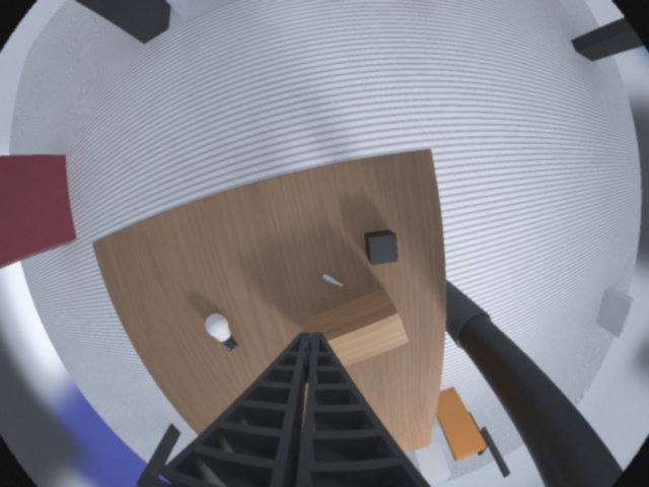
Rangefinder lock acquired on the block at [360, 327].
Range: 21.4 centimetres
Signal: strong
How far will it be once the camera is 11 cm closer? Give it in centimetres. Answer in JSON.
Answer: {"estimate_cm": 10.4}
